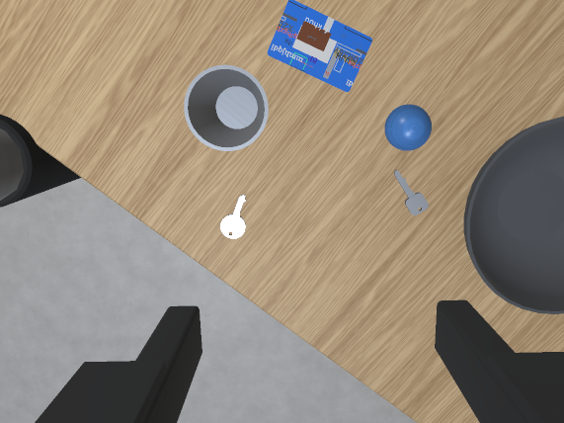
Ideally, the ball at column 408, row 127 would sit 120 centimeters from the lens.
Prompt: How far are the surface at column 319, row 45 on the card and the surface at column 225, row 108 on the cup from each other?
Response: Approx. 10.6 centimeters.

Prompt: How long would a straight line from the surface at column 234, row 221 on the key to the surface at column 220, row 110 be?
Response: Approx. 11.1 centimeters.

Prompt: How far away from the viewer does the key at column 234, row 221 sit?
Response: Approx. 46.3 centimeters.

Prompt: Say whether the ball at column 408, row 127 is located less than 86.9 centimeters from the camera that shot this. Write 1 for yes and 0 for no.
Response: 1

